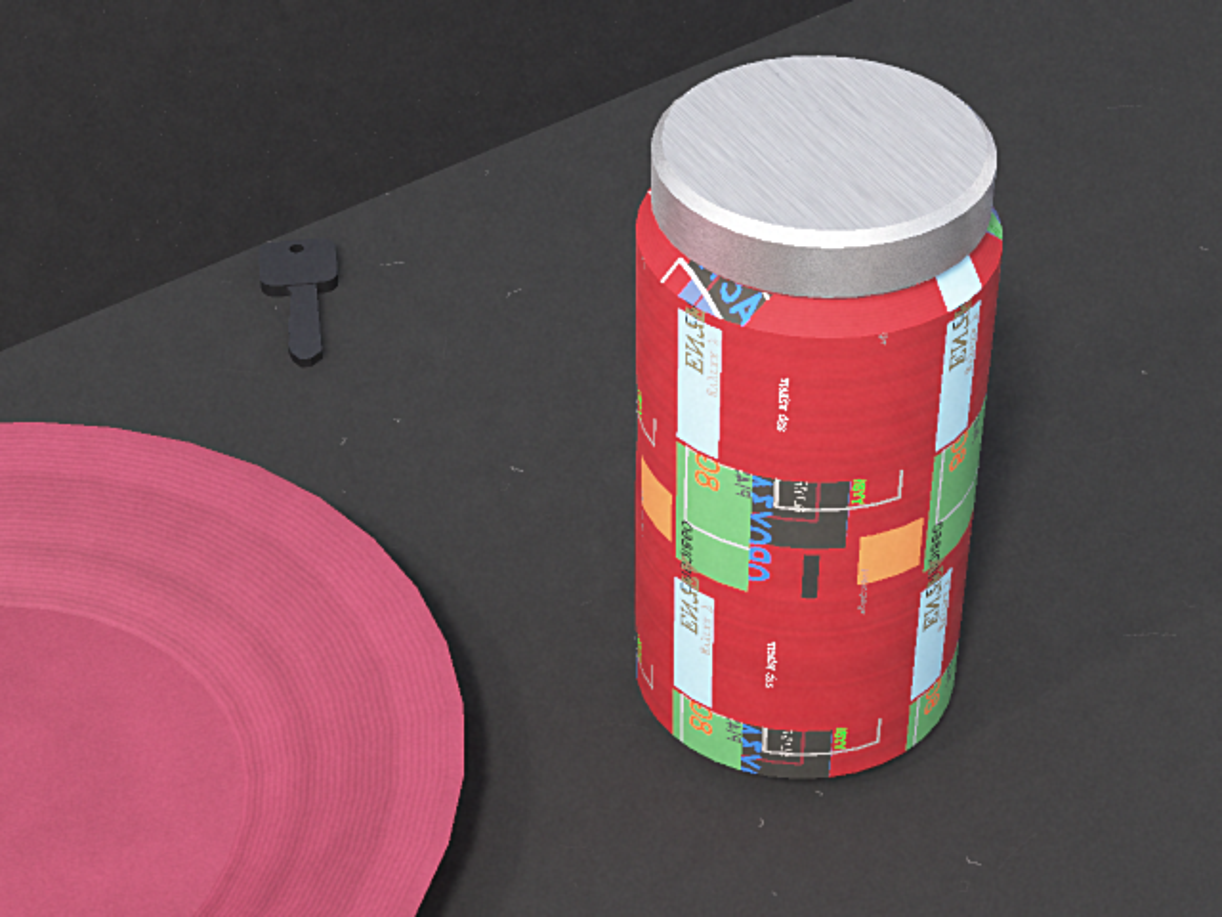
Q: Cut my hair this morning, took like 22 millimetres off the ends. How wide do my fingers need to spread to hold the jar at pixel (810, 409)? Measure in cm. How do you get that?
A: Depth: about 50.2 cm
Edge pixels: (636, 417), (982, 417)
Size in the image = 982 - 636 = 346 px
Focal length: about 2560 px
Physical size = depth * size in the image / focal length = 50.2 * 346 / 2560 = 6.8 cm
